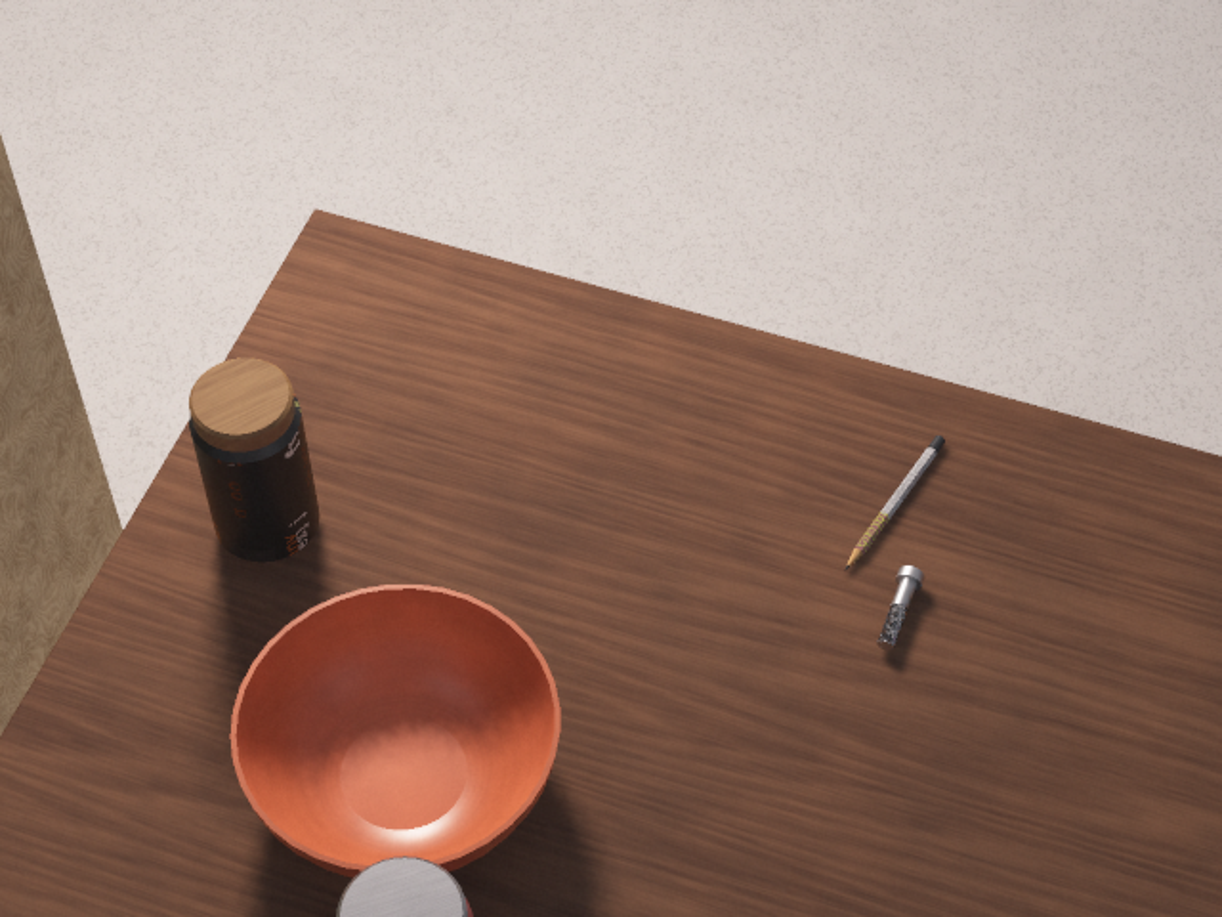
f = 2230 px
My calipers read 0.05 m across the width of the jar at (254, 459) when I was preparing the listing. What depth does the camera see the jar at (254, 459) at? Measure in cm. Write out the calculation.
Real span ≈ 5.0 cm (as stated)
Edge pixels: (201, 473), (306, 446)
Apparent span = √((306 - 201)² + (473 - 446)²) = 108 px
Depth = focal length × real span / apparent span = 2230 × 5.0 / 108 = 103.2 cm
